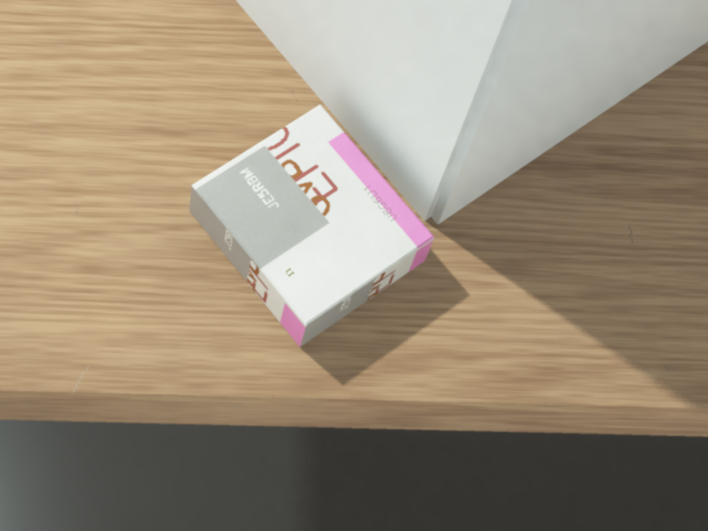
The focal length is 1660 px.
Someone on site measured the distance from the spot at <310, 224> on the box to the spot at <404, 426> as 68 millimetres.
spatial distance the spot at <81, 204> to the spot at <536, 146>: 139 millimetres.
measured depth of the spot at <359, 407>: 481 millimetres.
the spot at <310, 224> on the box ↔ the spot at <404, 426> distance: 68 millimetres.
